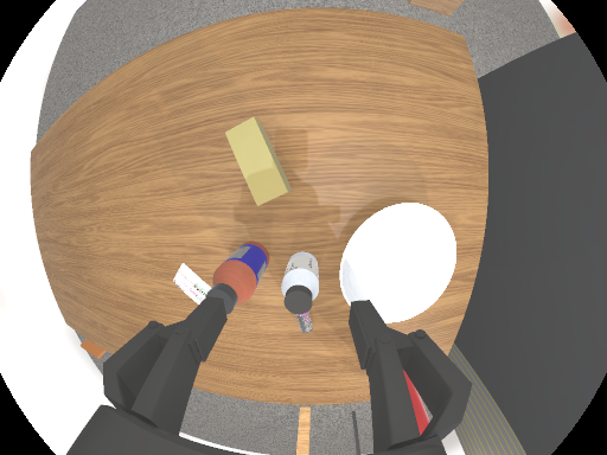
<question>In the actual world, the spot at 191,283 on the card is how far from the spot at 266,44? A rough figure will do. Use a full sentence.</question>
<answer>Measured in 3D, the distance from the spot at 191,283 on the card to the spot at 266,44 is 42 cm.</answer>
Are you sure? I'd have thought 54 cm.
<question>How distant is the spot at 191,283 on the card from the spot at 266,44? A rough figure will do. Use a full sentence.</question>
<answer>The spot at 191,283 on the card and the spot at 266,44 are 42 cm apart.</answer>
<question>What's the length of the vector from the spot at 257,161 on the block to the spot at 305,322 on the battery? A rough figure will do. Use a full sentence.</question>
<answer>Going straight from the spot at 257,161 on the block to the spot at 305,322 on the battery covers 24 cm.</answer>
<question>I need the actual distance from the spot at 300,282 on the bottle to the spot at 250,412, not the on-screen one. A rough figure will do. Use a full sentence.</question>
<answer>The straight-line distance between the spot at 300,282 on the bottle and the spot at 250,412 is 271 cm.</answer>
